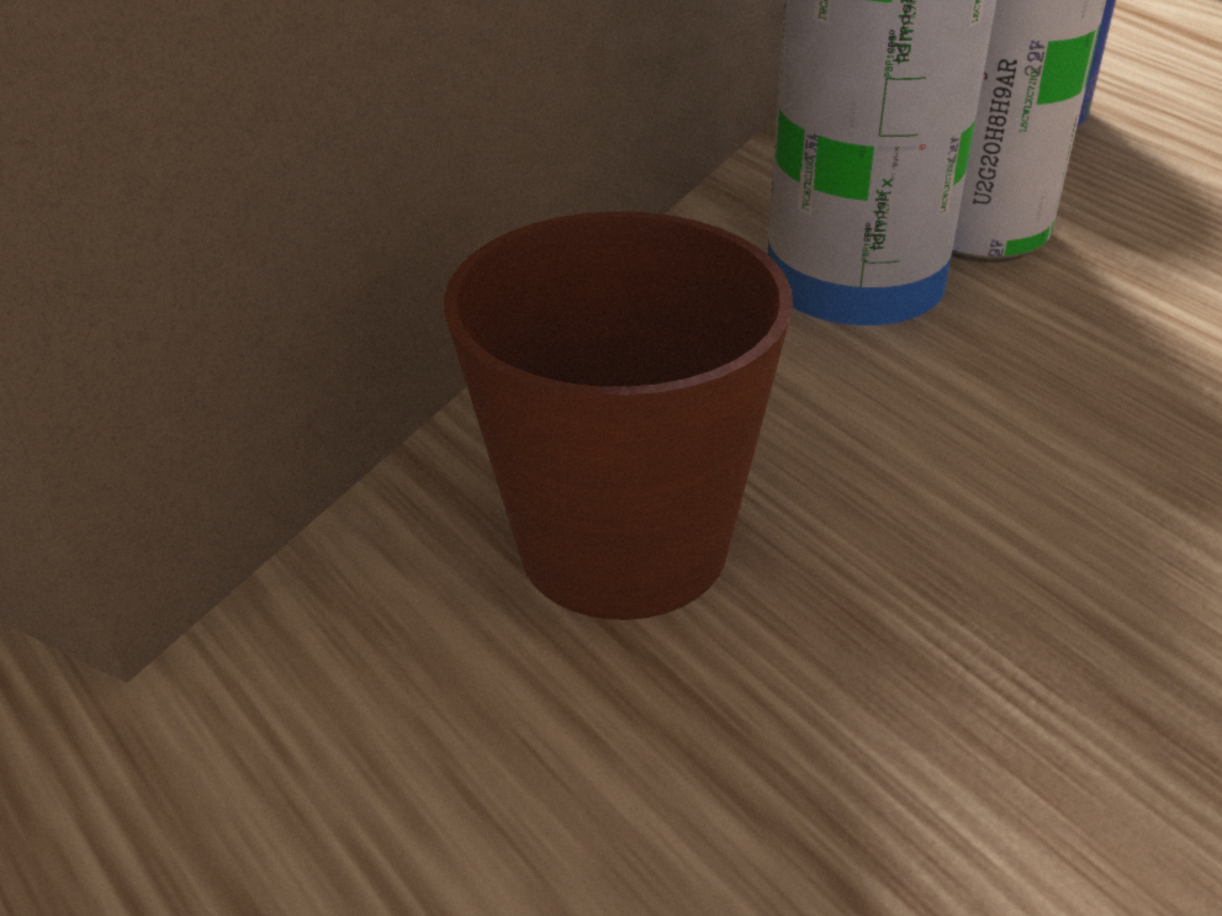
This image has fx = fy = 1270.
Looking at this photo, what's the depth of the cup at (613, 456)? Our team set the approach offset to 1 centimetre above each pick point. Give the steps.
Physical span ≈ 7.1 cm
Edge pixels: (463, 370), (754, 448)
Apparent span = √((754 − 463)² + (448 − 370)²) = 301 px
Distance from the camera = focal length × physical span ÷ apparent span = 1270 × 7.1 ÷ 301 = 30.0 cm
